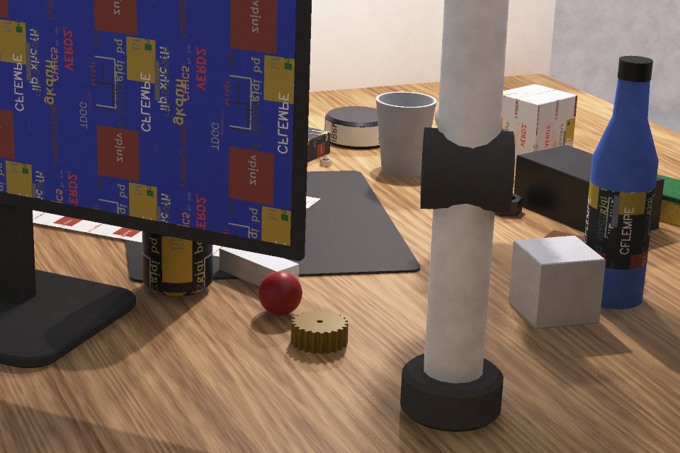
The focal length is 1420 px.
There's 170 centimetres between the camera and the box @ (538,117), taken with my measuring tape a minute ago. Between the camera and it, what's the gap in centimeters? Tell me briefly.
Using the given value, 170 centimetres.
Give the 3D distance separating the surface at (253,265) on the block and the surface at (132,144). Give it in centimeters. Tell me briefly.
I get 23.3 centimetres.
